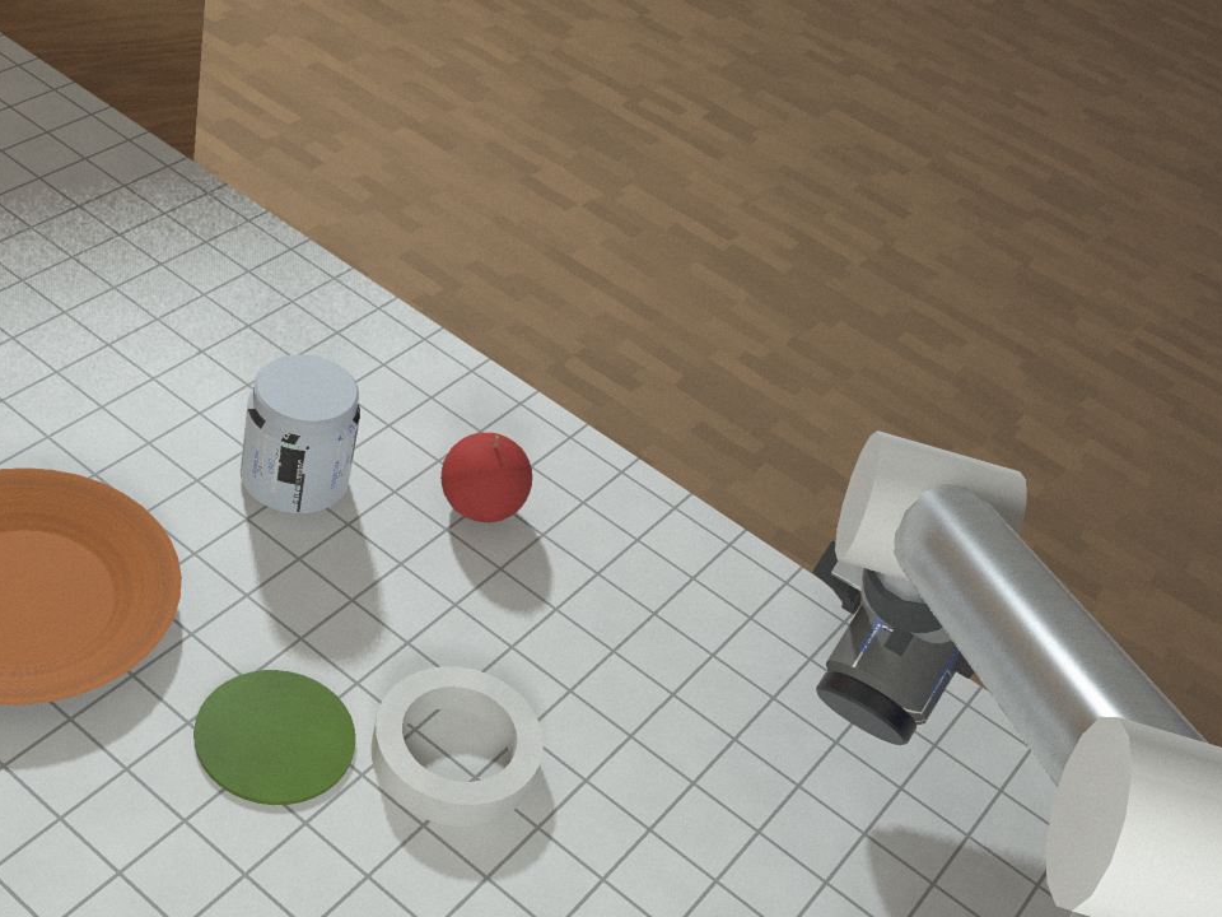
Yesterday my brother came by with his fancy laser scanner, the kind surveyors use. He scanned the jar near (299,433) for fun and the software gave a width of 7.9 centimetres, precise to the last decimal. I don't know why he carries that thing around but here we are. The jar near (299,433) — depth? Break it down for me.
Real span ≈ 7.9 cm (given)
Edge pixels: (245, 426), (355, 441)
Apparent span = √((355 - 245)² + (441 - 426)²) = 111 px
Focal length ≈ 1620 px
Distance from the camera = focal length · real span / apparent span = 1620 · 7.9 / 111 = 115.3 cm
